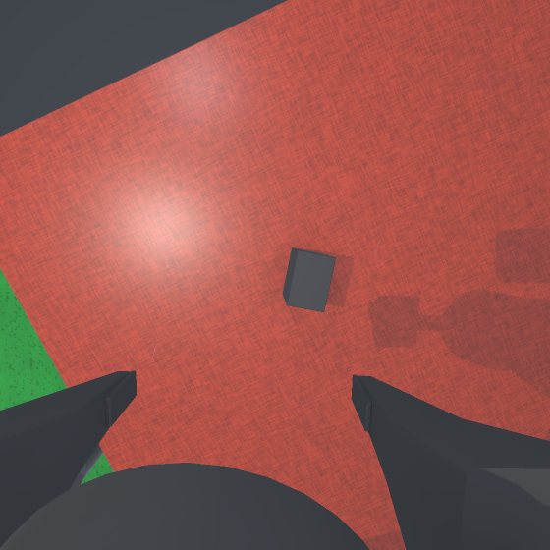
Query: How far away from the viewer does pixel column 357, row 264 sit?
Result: Roughly 512 millimeters
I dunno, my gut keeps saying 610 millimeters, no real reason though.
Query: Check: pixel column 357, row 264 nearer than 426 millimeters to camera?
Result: No
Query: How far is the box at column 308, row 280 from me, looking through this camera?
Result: Roughly 424 millimeters
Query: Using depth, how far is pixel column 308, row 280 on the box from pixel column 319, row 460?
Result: Roughly 289 millimeters
